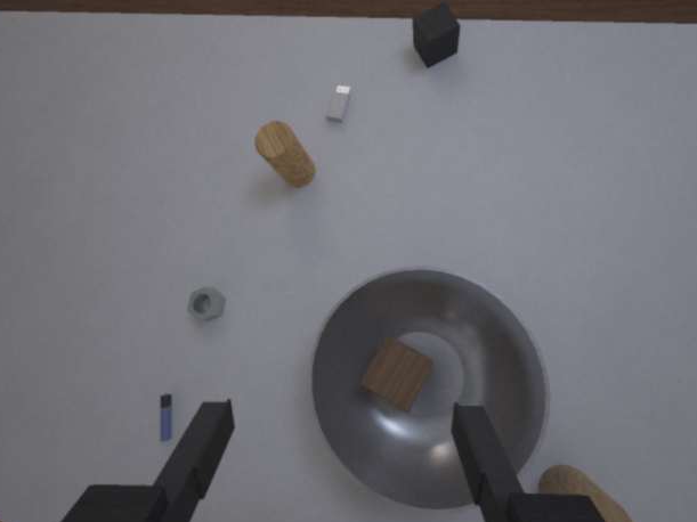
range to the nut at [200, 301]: 0.364 metres.
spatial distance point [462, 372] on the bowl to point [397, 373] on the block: 0.069 metres.
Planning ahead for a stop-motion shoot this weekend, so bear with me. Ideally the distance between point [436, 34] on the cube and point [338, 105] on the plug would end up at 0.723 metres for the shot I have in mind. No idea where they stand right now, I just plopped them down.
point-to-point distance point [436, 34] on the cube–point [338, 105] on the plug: 0.117 metres.
